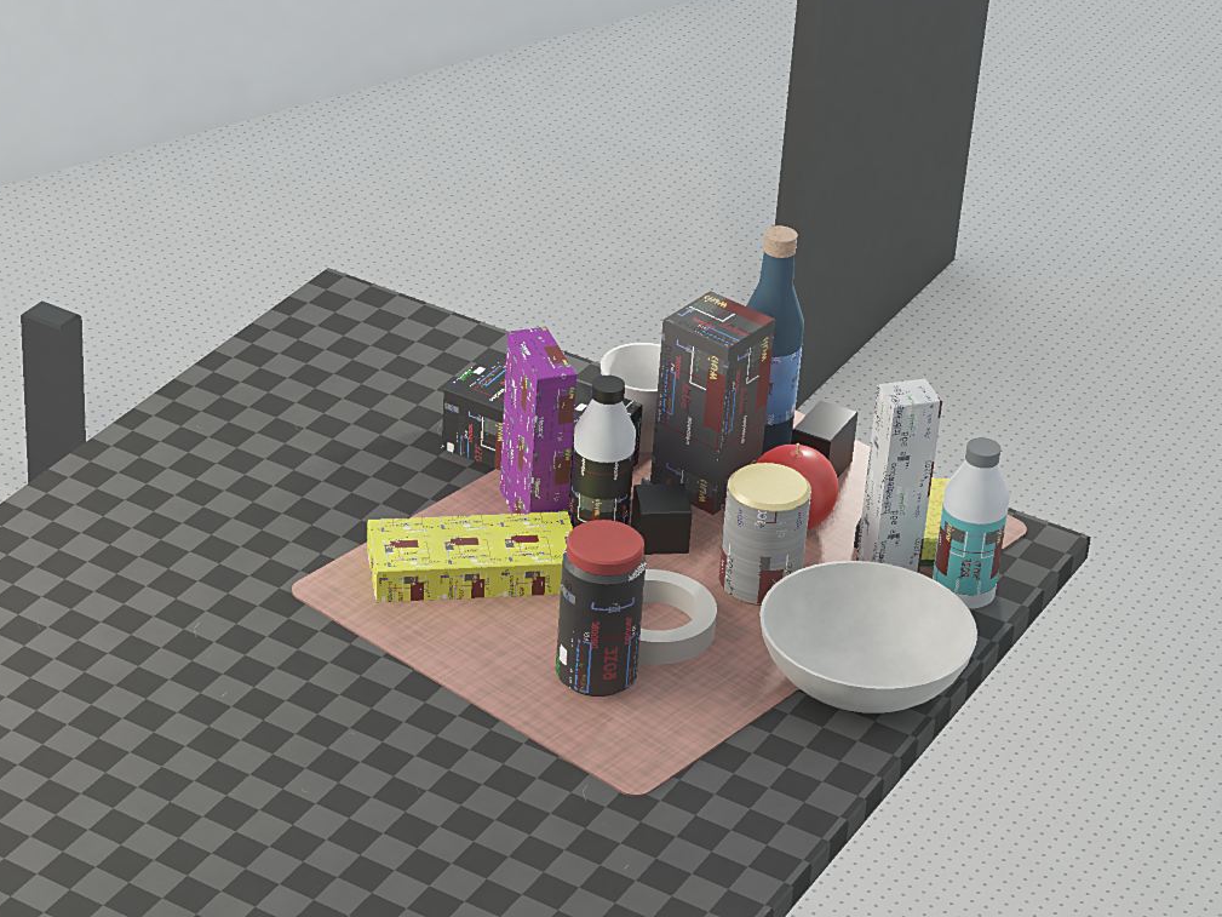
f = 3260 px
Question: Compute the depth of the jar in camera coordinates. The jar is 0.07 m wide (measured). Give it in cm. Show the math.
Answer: Physical span ≈ 7.0 cm, as given
Edges: (560, 605), (641, 610)
Span in pixels = √((641 − 560)² + (610 − 605)²) = 81 px
Depth = focal length × physical span ÷ span in pixels = 3260 × 7.0 ÷ 81 = 281.7 cm
